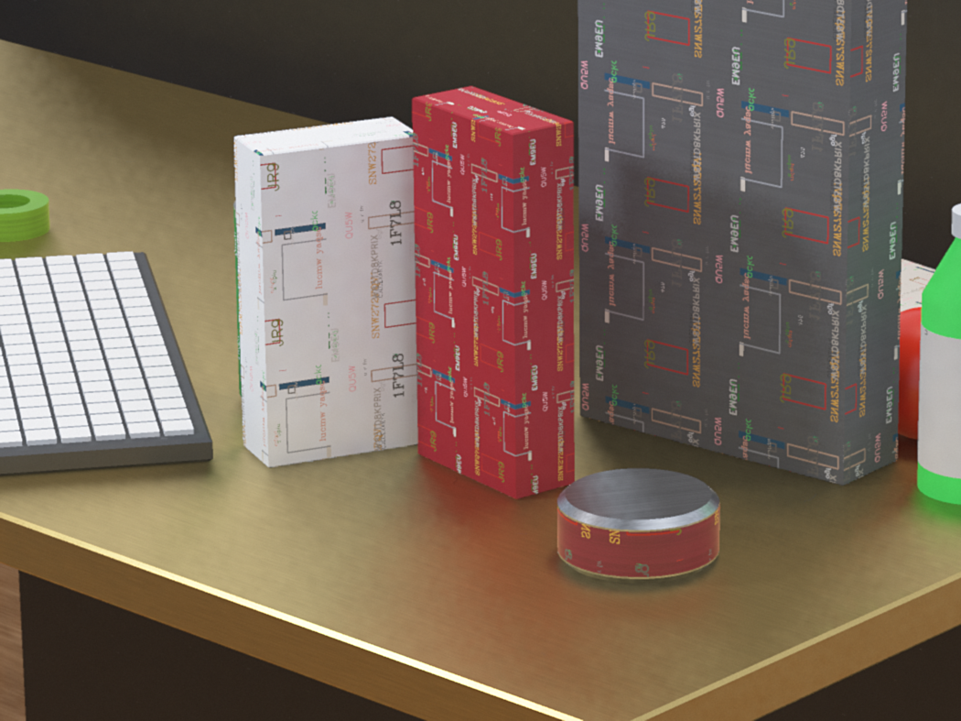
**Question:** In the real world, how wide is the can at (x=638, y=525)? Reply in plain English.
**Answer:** The width of the can at (x=638, y=525) is 8cm.

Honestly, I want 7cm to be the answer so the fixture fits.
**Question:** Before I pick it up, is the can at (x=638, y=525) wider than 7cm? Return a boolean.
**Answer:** true

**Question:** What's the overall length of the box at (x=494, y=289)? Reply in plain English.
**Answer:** The true length of the box at (x=494, y=289), not its pixel size, is 22cm.

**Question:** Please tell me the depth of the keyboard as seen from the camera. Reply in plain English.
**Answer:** The keyboard is at a depth of 252cm.

